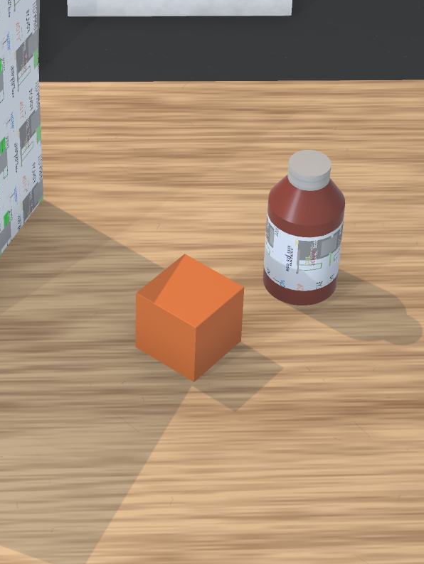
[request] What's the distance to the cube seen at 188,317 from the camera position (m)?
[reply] Looks like 1.32 m.
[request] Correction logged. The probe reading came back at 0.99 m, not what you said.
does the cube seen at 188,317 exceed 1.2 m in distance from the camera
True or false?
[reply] False
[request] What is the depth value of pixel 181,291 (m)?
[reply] It's 1 m away.
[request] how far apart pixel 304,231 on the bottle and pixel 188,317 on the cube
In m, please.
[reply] It comes to 0.08 m.
